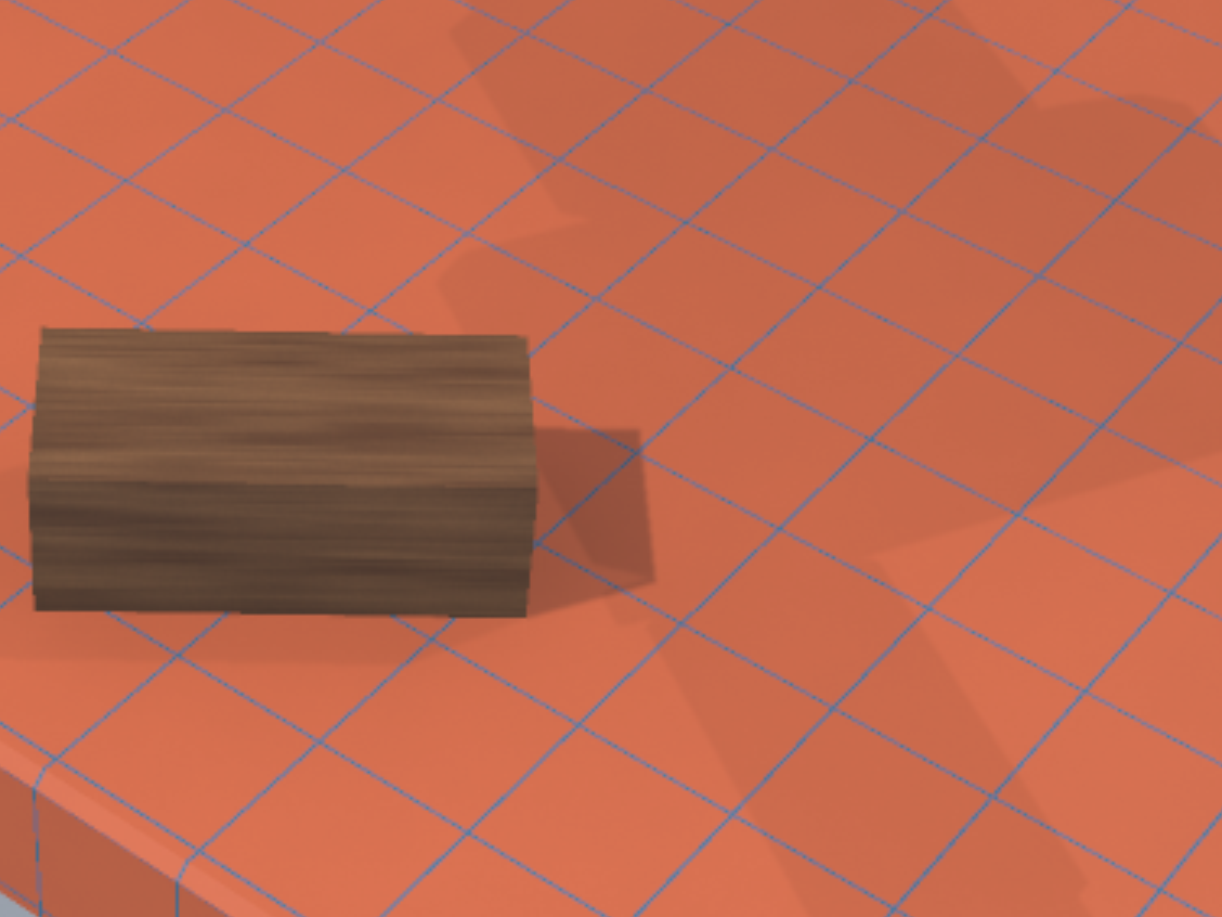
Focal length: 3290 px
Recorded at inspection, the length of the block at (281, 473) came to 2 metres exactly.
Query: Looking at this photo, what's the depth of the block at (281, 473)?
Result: 0.422 metres
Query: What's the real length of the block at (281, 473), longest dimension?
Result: Roughly 0.065 metres. The 2 metres figure must have the wrong number or unit.
